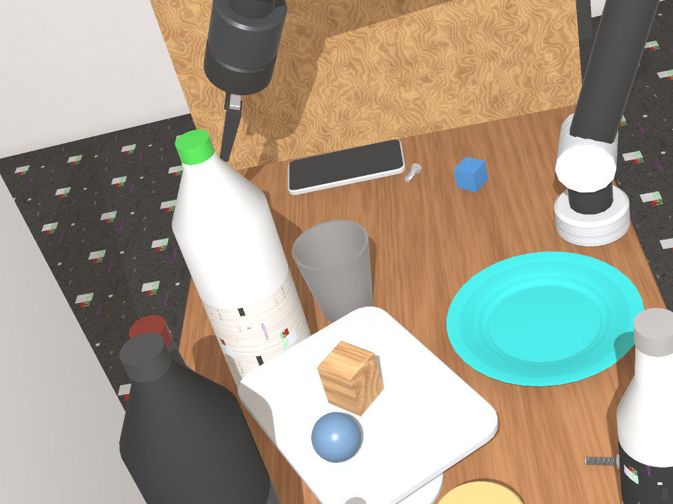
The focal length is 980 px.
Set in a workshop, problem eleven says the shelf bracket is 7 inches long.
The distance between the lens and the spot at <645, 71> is 119 inches.
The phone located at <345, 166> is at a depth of 51 inches.
